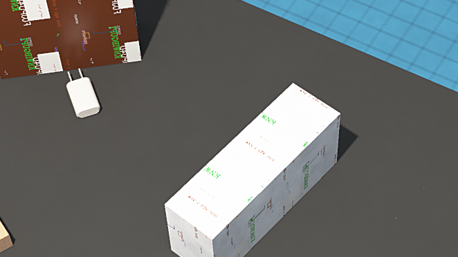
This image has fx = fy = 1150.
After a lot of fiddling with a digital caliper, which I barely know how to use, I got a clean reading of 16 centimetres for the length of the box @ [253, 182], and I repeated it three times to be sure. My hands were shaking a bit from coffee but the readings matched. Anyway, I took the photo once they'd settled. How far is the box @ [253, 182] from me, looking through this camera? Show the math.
Actual span ≈ 16.0 cm (as stated)
Edges: (179, 255), (328, 106)
Apparent span = √((328 - 179)² + (255 - 106)²) = 211 px
Depth = focal length × actual span / apparent span = 1150 × 16.0 / 211 = 87.2 cm
